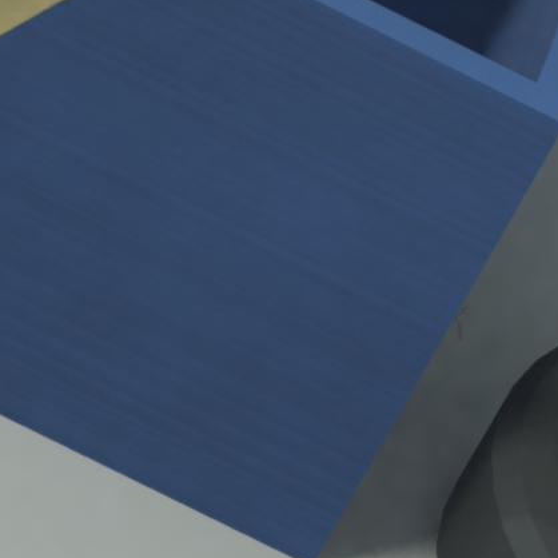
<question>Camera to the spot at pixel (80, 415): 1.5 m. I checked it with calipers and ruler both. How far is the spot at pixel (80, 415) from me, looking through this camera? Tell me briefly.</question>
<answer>The depth is 1.5 m.</answer>
